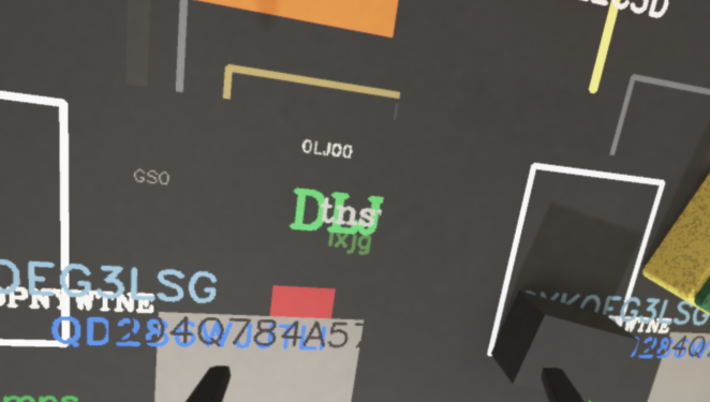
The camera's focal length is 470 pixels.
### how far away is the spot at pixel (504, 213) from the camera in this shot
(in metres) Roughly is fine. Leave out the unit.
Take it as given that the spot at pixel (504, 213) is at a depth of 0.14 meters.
0.14

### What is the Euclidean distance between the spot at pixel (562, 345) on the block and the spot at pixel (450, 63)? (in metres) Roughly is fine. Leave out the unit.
0.09

